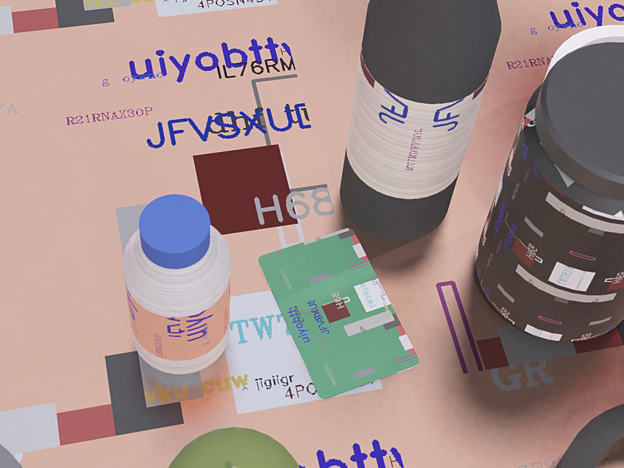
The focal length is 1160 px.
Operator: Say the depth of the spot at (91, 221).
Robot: Roughly 60.6 cm.
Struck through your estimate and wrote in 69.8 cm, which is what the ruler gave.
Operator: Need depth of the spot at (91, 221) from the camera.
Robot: 69.8 cm.
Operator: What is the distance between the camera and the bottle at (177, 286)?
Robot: Roughly 57.7 cm.
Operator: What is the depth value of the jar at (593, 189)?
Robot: Roughly 55.3 cm.
